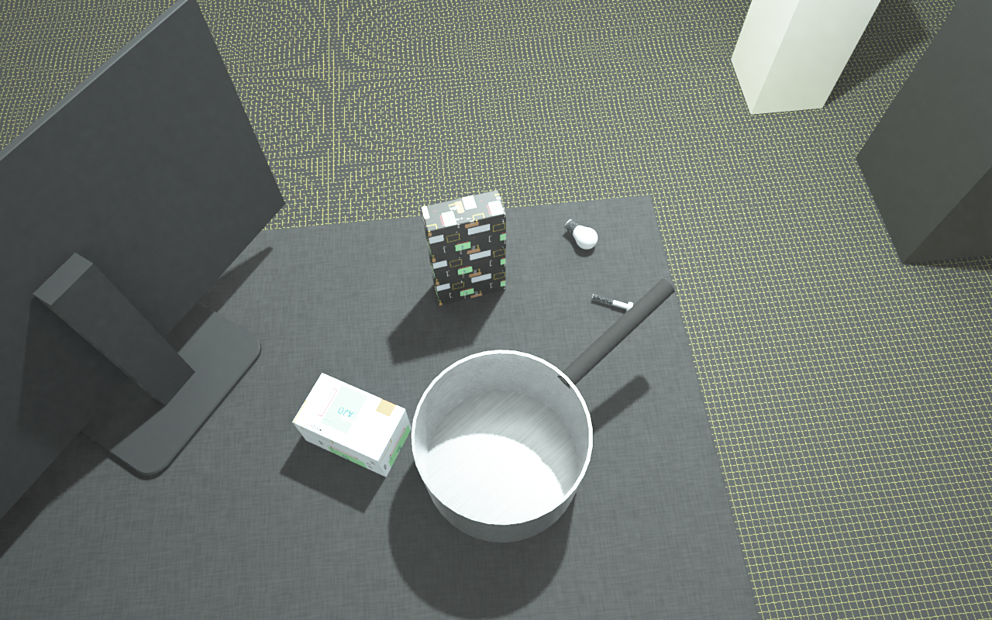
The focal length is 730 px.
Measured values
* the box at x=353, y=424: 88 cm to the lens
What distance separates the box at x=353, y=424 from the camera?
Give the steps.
Depth ≈ 88.0 cm (as stated)
No estimate is needed, so the answer is 88.0 cm.
